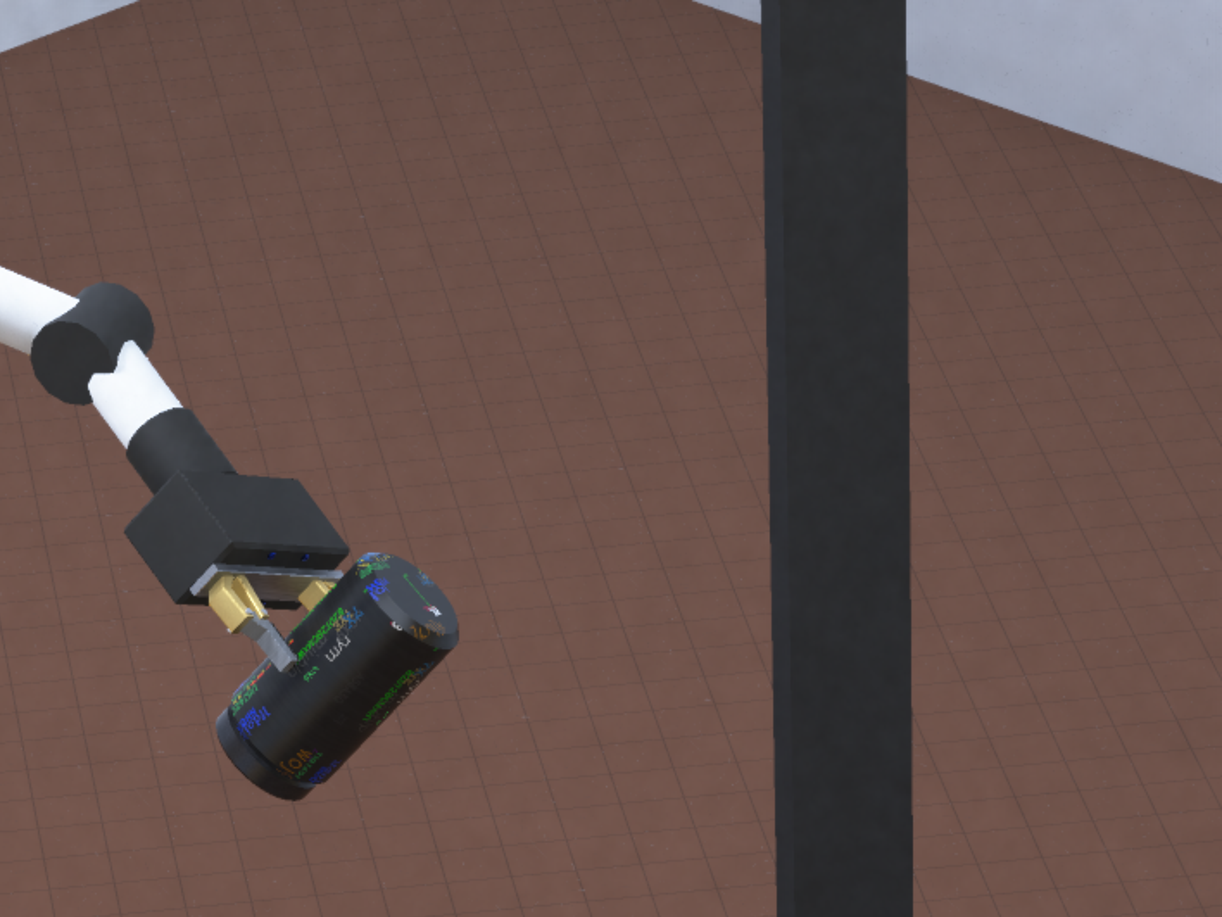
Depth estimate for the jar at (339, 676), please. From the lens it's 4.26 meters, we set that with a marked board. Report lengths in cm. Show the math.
Depth ≈ 426.0 cm (from the question)
Answer: 426.0 cm
